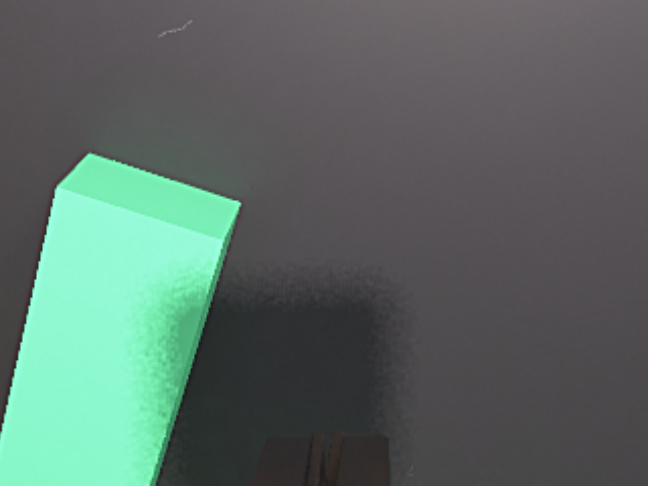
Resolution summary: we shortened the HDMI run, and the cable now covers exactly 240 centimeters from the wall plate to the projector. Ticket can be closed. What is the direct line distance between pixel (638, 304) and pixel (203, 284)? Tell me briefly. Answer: roughly 13.2 centimeters
